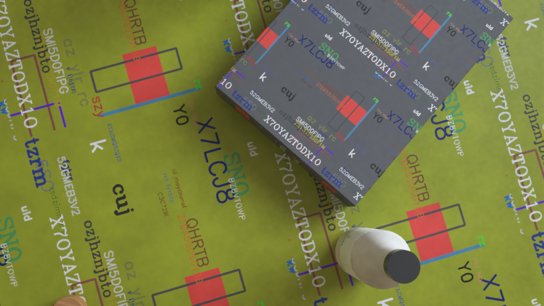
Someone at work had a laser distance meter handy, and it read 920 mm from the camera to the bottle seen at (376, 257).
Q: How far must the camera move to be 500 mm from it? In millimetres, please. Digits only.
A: 420
